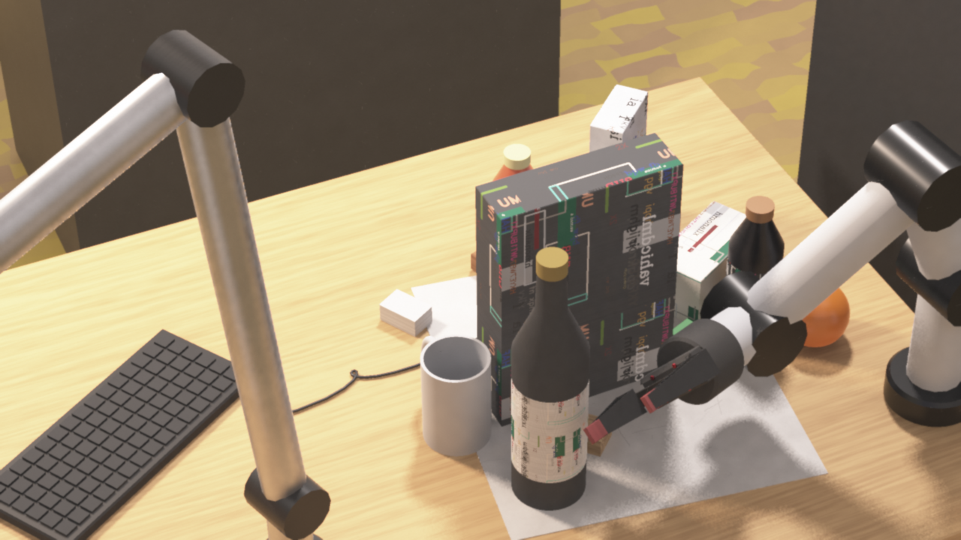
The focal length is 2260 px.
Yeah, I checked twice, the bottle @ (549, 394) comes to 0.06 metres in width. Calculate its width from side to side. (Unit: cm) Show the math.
Real span = 6.0 cm (as stated)
Answer: 6.0 cm
